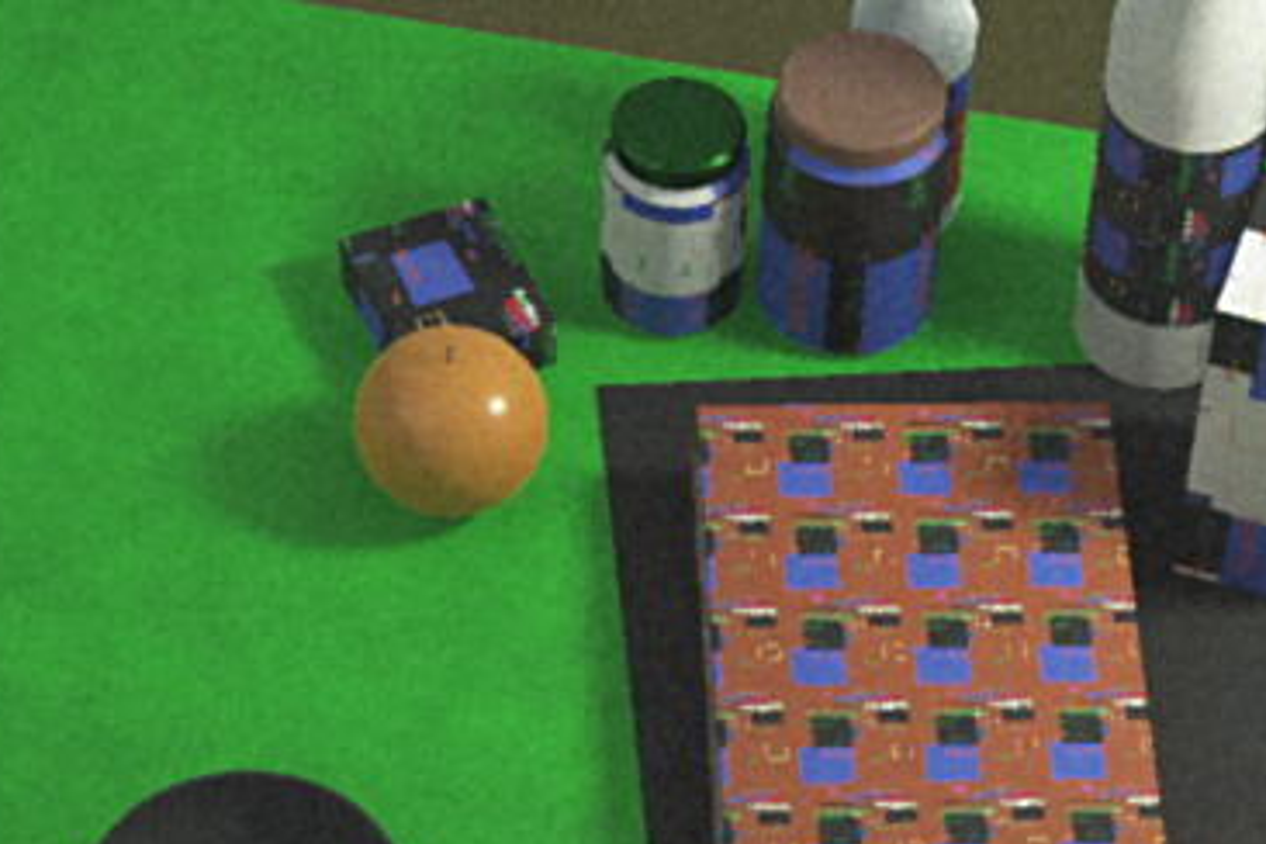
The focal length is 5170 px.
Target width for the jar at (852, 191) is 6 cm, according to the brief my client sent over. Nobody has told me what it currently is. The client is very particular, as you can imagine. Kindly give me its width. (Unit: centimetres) 8 cm
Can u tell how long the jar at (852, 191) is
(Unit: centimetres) 15 cm
